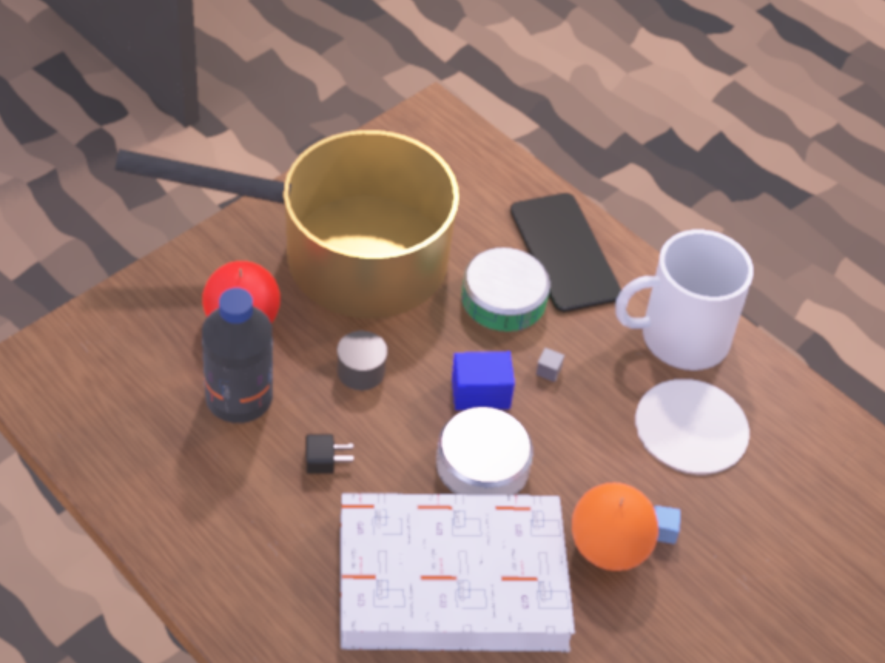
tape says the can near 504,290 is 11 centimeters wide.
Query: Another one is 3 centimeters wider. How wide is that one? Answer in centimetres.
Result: 14 centimeters
